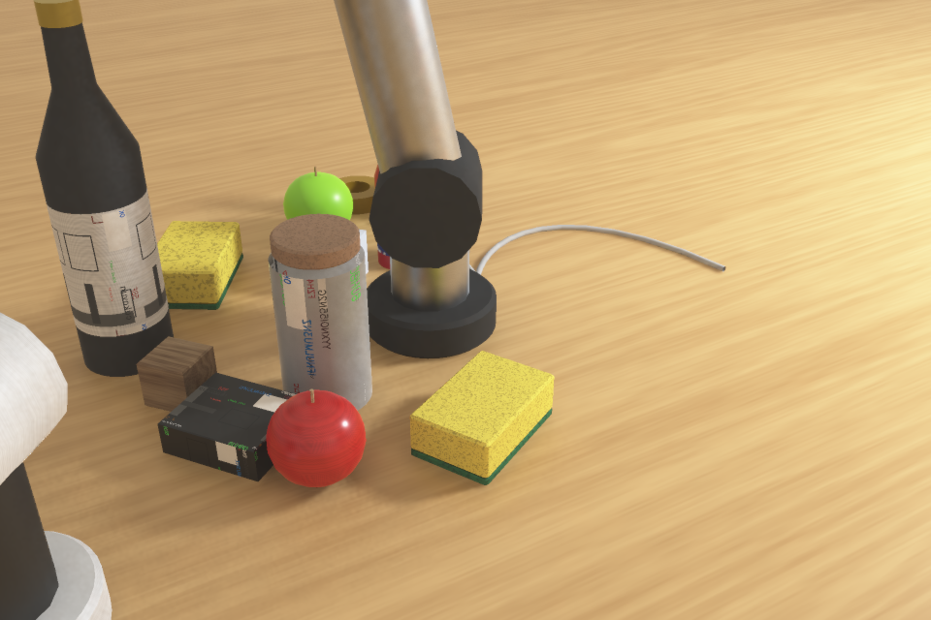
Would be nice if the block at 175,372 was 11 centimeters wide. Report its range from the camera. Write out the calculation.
Real size ≈ 6.3 cm
Edges: (143, 396), (204, 344)
Size in the image = sqrt((204 - 143)^2 + (396 - 344)^2) = 80 px
Focal length ≈ 970 px
Depth = focal length * real size / size in the image = 970 * 6.3 / 80 = 76.4 cm
